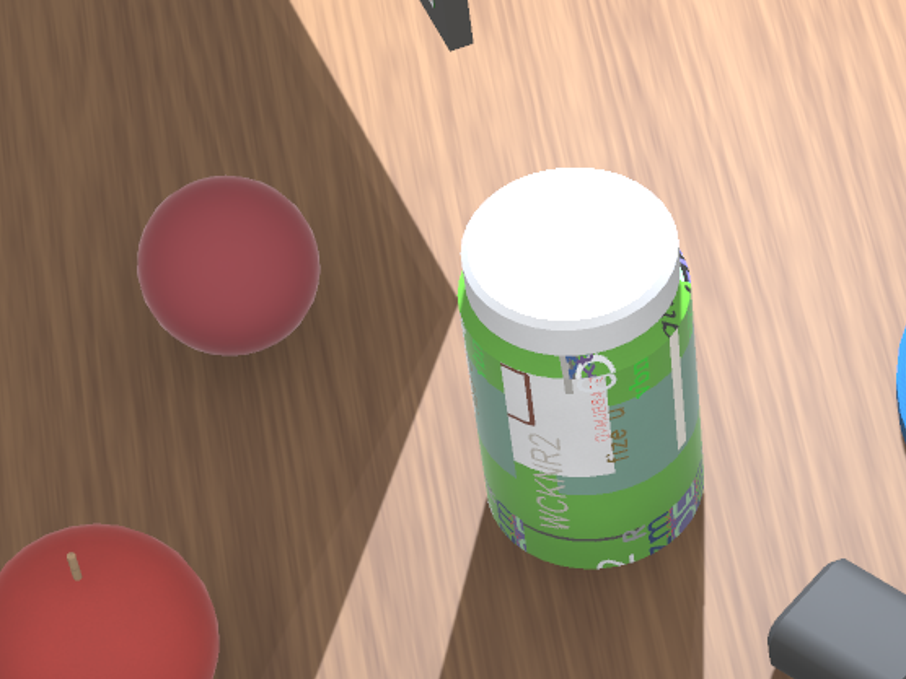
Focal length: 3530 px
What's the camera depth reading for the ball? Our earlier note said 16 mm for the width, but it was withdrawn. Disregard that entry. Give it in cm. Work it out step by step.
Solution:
Actual size ≈ 5.5 cm
Edges: (137, 266), (318, 266)
Size in the image = 318 - 137 = 181 px
Depth = focal length × actual size / size in the image = 3530 × 5.5 / 181 = 107.3 cm
